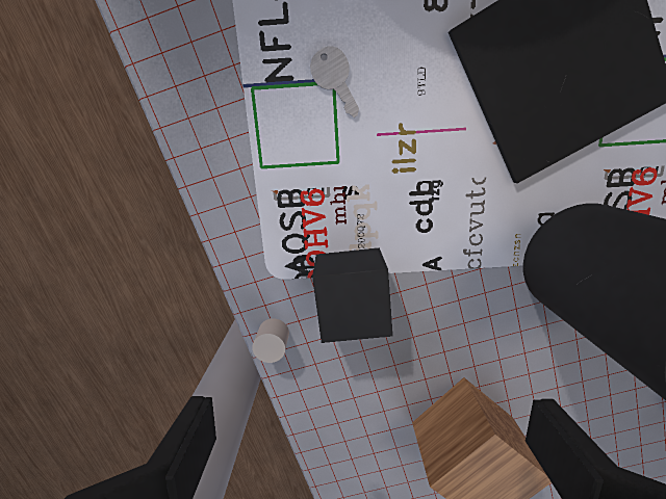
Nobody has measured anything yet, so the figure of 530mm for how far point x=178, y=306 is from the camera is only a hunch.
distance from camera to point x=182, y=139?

~229mm

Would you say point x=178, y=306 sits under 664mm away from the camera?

no

